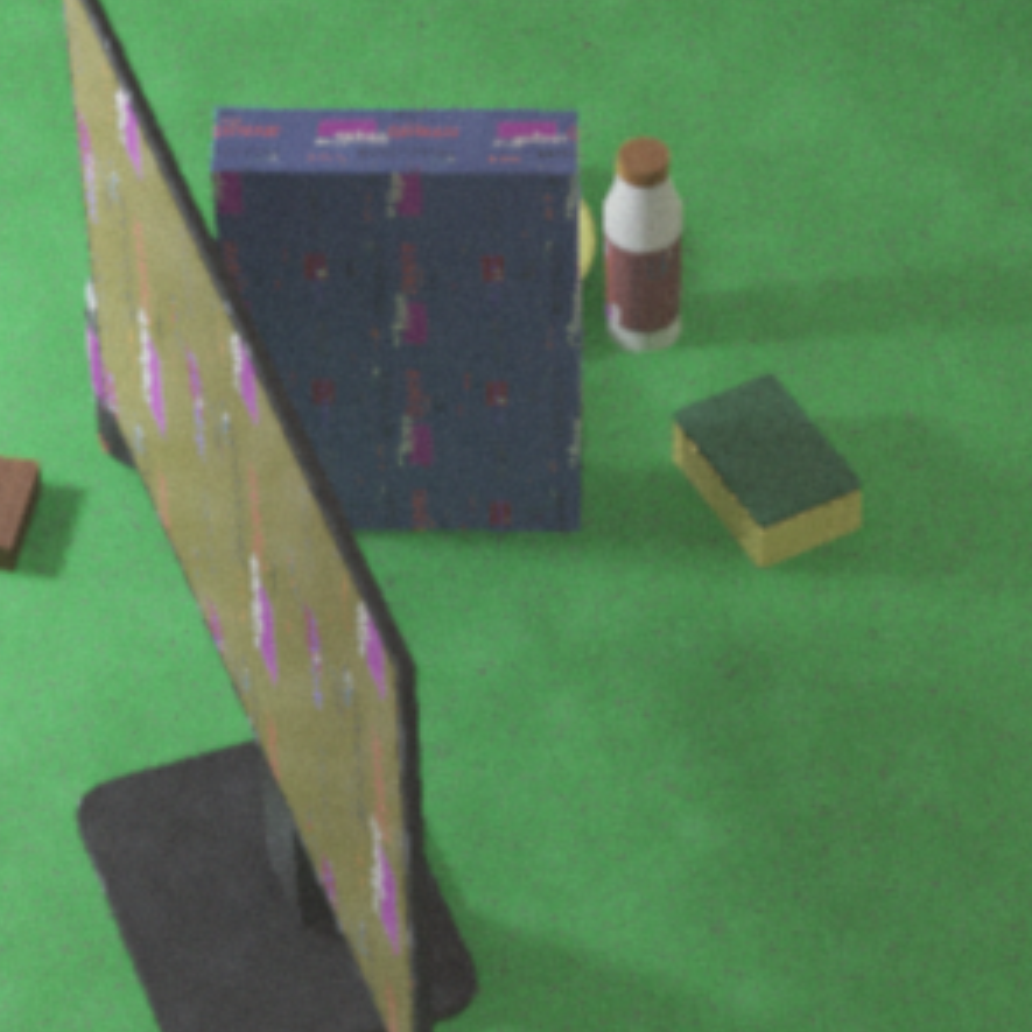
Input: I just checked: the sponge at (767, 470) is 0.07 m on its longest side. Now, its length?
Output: 0.07 m.
